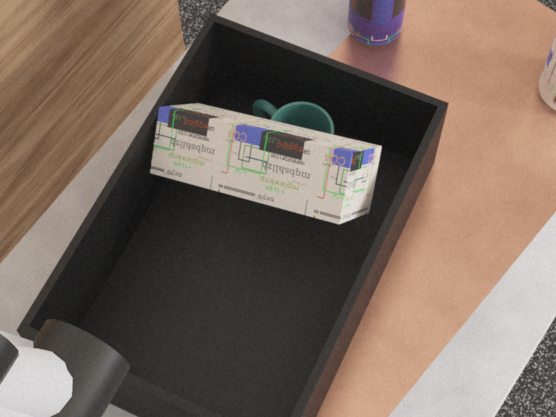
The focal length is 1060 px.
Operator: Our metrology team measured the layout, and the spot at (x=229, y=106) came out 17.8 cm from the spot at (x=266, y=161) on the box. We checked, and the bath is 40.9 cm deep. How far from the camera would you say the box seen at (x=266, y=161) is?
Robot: Approx. 85.7 cm
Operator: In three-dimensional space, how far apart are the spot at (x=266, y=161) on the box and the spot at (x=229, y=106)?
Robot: 17.8 cm
